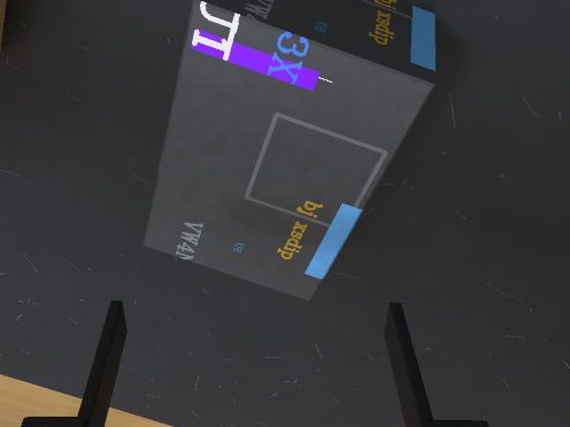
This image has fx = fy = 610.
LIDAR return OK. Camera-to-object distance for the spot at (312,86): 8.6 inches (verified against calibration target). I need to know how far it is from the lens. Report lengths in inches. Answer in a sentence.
The spot at (312,86) sits 8.6 inches from the camera.
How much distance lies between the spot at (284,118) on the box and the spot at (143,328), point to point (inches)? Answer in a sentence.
The Euclidean distance from the spot at (284,118) on the box to the spot at (143,328) measures 10.6 inches.
